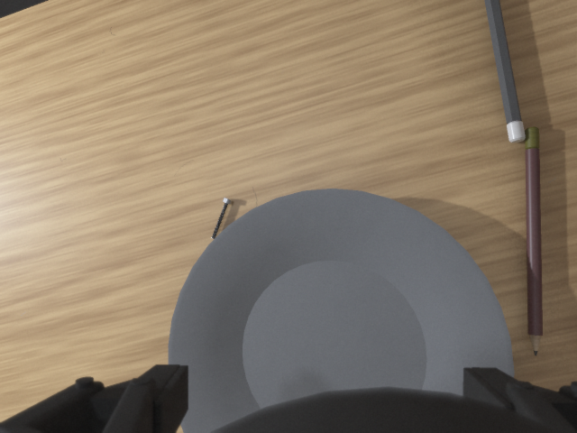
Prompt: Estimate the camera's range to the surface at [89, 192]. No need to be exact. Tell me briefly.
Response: Depth: 30 cm.

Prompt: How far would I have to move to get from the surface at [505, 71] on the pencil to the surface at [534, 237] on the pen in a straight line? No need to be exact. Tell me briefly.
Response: Straight line: 10 cm.

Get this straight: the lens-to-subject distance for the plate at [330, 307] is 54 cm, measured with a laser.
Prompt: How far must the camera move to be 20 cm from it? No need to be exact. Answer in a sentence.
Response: Going by the figure you gave, it's 34 cm.

